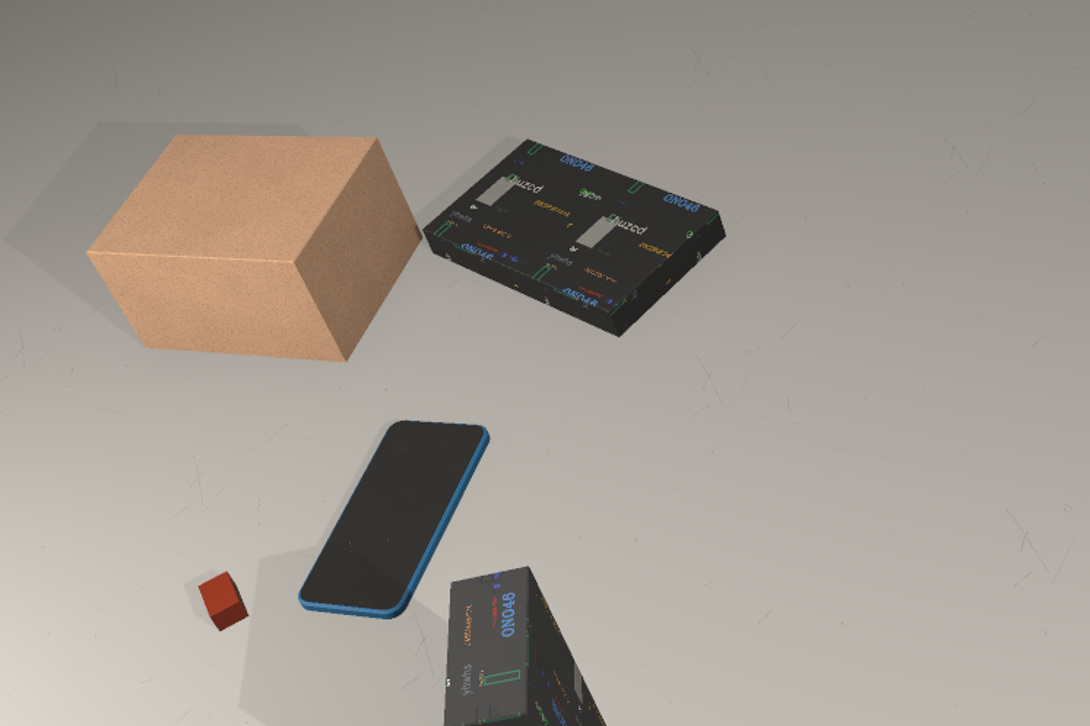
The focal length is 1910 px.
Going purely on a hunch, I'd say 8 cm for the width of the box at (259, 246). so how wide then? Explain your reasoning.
Depth ≈ 136.0 cm
Endpoints: (252, 353), (257, 135)
Size in pixels = √((257 − 252)² + (353 − 135)²) = 218 px
Actual size = depth × size in pixels / focal length = 136.0 × 218 / 1910 = 15.5 cm
